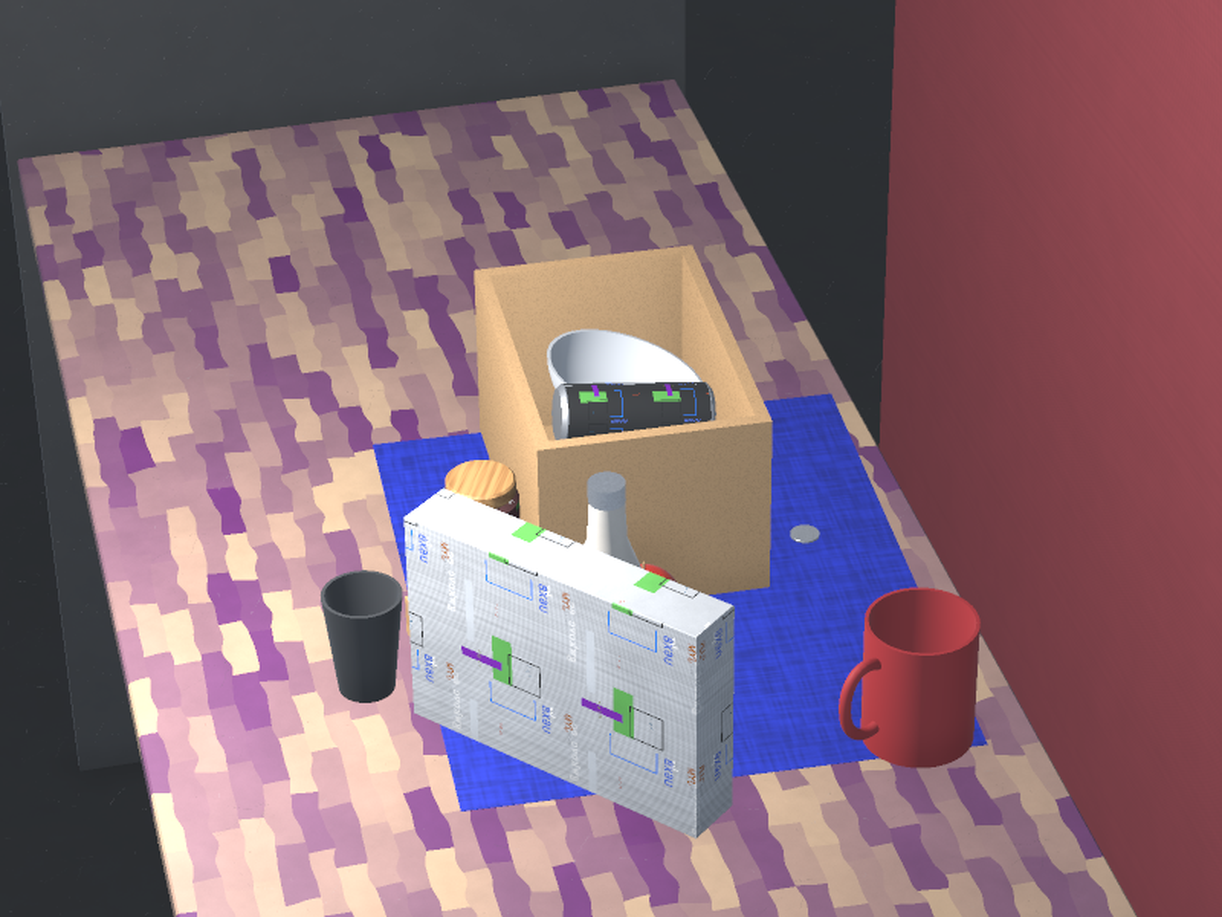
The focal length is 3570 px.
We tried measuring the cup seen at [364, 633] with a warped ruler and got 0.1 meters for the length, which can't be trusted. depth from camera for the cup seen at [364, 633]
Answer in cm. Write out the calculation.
Actual size ≈ 10.8 cm
Endpoints: (362, 570), (362, 702)
Size in pixels = 702 - 570 = 132 px
Distance from the camera = focal length * actual size / size in pixels = 3570 * 10.8 / 132 = 292.1 cm
